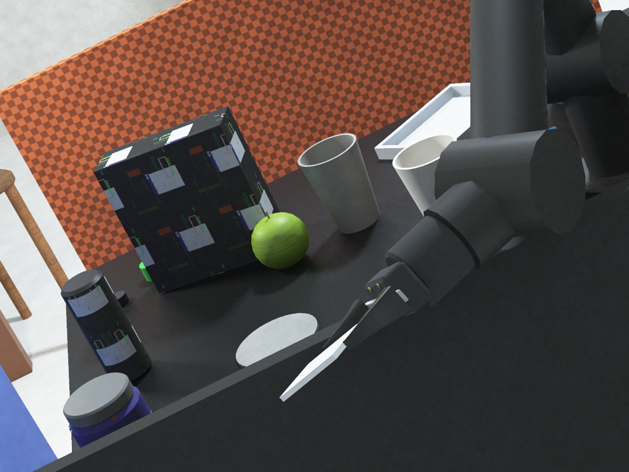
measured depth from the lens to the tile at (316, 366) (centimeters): 110.4
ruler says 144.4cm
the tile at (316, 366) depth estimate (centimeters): 144.4
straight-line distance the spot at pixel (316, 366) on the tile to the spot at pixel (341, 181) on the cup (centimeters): 79
